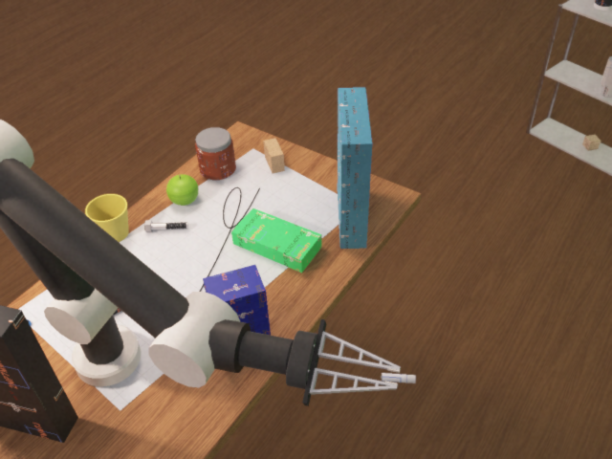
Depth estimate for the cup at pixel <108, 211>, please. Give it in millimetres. 1457 mm
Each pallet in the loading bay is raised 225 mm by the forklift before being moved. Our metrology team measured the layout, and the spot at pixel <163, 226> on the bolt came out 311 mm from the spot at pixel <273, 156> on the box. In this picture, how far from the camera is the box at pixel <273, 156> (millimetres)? 1561 mm
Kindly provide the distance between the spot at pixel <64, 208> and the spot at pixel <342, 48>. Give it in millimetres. 2973 mm
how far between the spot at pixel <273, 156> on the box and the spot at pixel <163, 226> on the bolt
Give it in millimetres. 311 mm
